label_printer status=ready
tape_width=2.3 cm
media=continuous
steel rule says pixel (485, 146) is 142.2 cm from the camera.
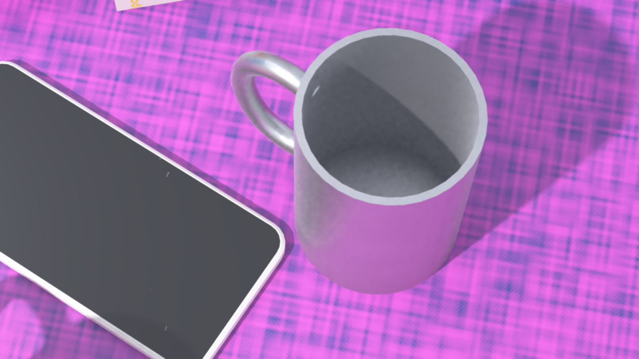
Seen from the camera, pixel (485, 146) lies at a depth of 142.2 cm.
